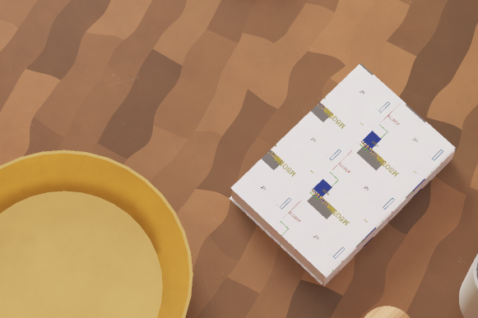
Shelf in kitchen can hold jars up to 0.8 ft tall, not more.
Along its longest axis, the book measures 0.6 ft.
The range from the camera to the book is 6.9 ft.
